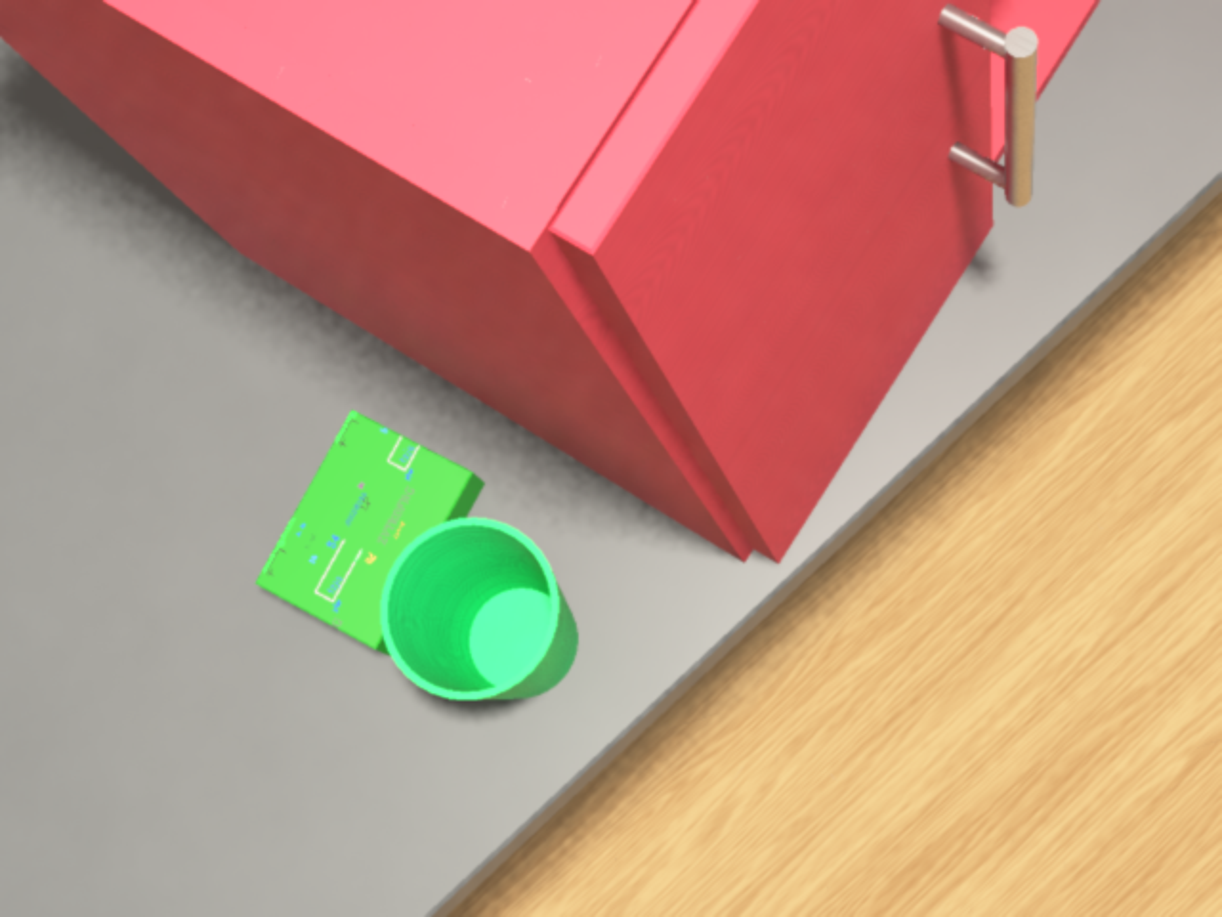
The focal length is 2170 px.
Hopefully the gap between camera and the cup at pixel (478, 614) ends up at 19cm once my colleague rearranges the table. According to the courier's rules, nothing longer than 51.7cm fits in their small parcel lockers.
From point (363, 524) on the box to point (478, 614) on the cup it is 6.9cm.
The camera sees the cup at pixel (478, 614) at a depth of 103.2cm.
